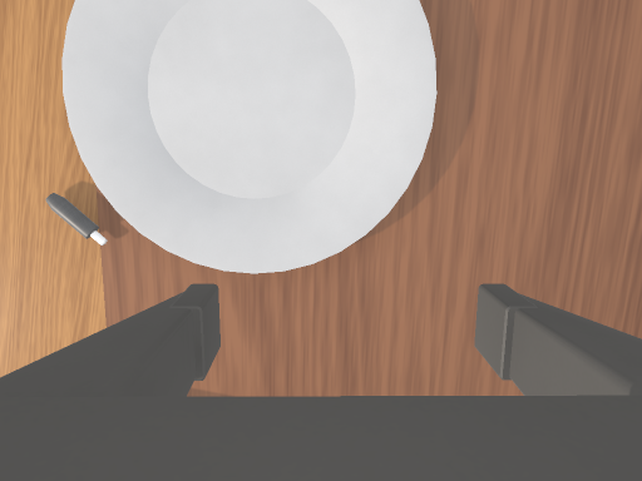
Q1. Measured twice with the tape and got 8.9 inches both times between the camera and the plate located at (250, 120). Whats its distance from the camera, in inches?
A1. The stated value is 8.9 inches.

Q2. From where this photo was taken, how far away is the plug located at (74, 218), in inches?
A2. 9.1 inches from the camera.

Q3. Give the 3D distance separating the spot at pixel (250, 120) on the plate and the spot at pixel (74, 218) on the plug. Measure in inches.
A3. Straight line: 4 inches.

